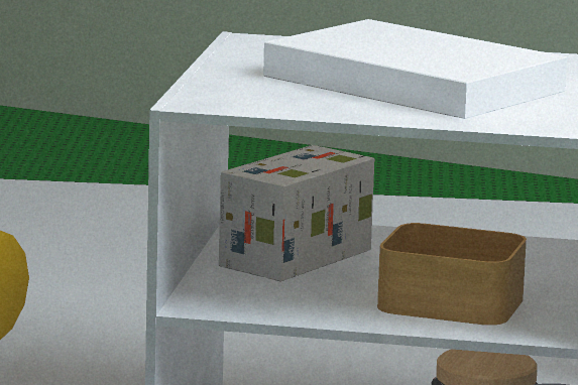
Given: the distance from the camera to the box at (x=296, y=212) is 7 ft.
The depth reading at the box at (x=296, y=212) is 7 ft.
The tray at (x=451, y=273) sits 7 ft from the camera.
